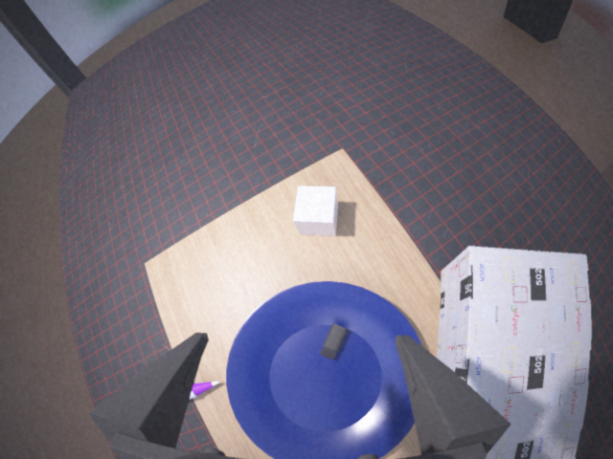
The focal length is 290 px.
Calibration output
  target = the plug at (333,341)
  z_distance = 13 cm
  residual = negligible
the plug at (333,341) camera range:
13 cm
